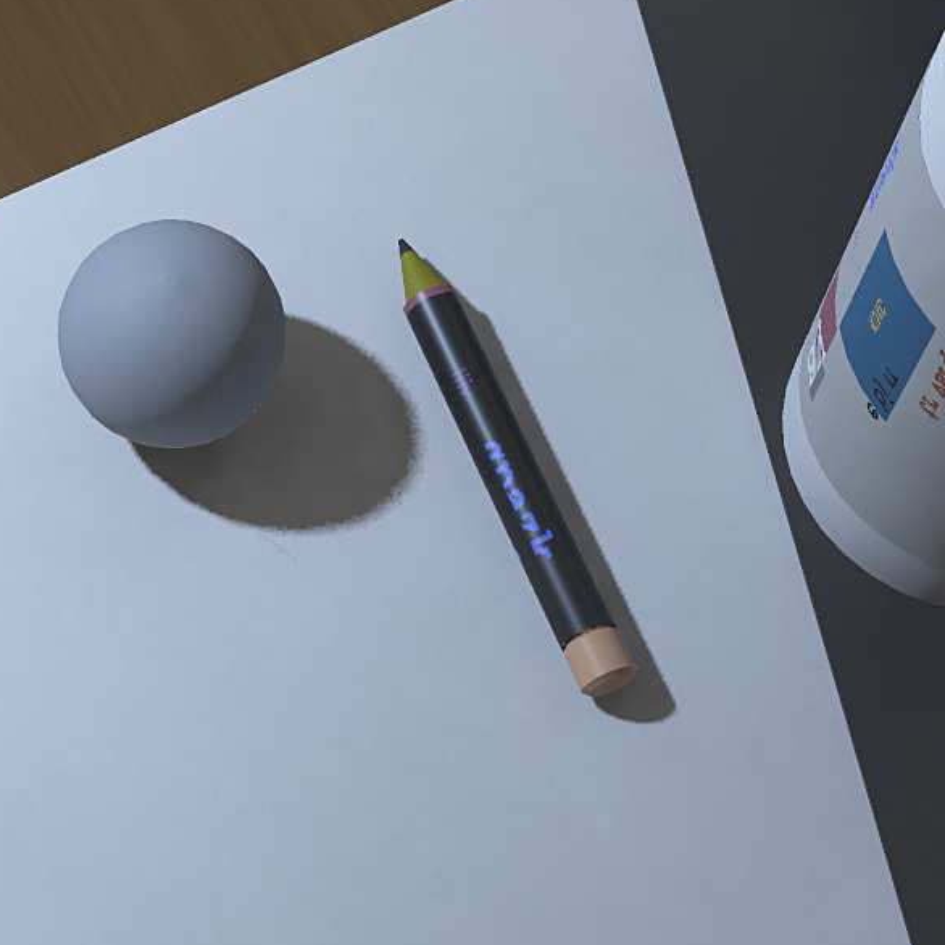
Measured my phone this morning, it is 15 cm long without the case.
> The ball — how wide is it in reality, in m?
0.039 m
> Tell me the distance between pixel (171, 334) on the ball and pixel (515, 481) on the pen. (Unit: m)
0.067 m
